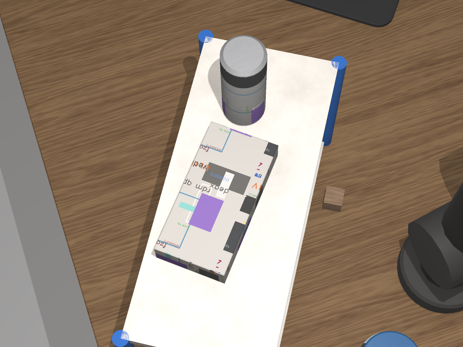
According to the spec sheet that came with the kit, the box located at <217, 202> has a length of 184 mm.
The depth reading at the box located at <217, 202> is 1144 mm.
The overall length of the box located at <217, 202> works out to 184 mm.
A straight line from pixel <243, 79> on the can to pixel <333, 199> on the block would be 379 mm long.
